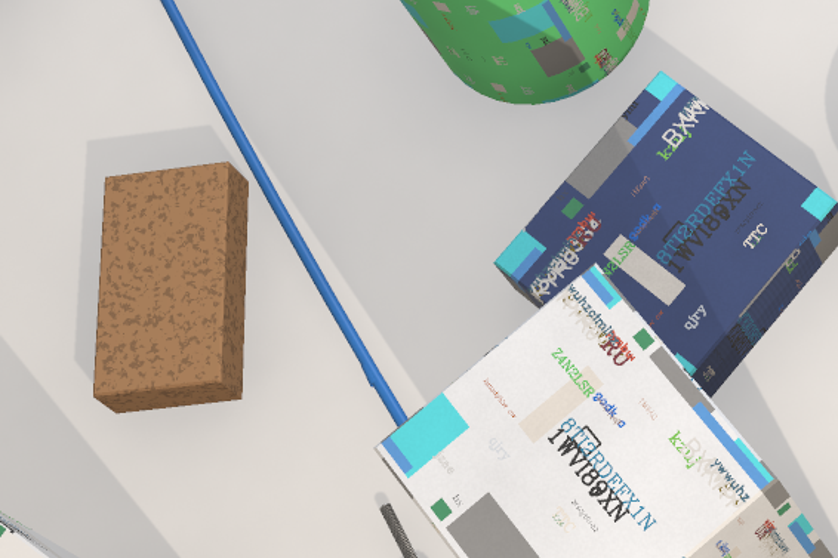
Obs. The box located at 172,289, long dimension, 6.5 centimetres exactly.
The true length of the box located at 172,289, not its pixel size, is 6.5 centimetres.
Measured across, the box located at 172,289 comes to 3.9 centimetres.
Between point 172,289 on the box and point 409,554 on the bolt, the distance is 9.9 centimetres.
